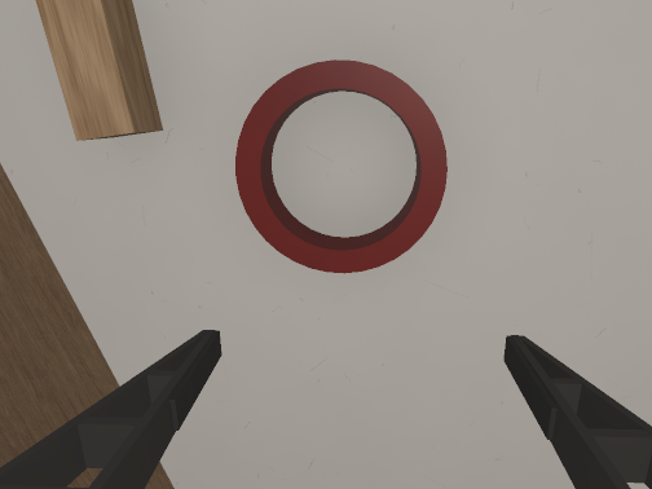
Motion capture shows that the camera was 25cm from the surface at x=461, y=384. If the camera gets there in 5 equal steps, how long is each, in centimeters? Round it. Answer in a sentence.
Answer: That comes to 5cm.
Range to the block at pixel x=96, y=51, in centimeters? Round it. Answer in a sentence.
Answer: The distance from the camera to the block at pixel x=96, y=51 is 19cm.
